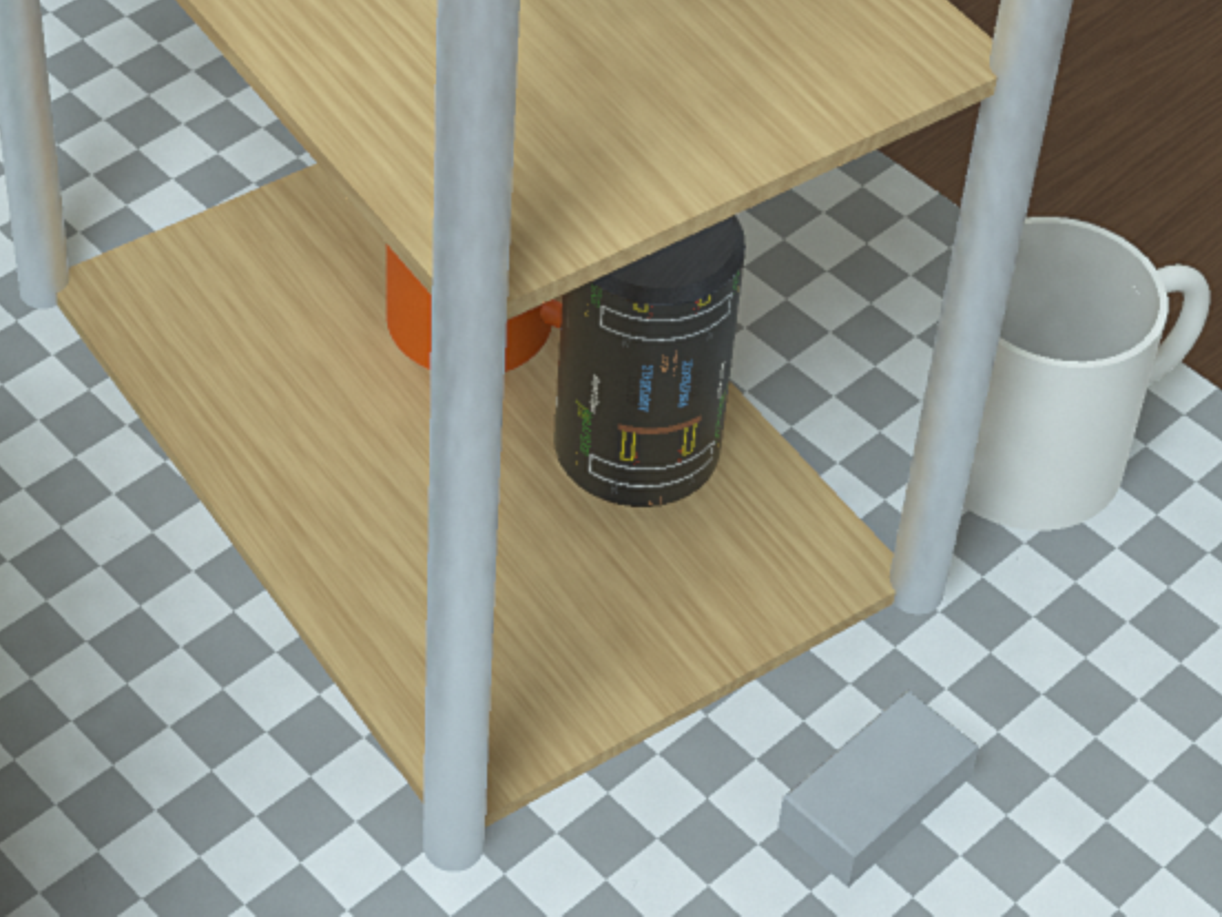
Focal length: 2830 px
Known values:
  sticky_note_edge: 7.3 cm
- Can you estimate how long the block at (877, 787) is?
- 7.1 cm
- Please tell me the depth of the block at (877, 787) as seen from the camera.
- 99.2 cm
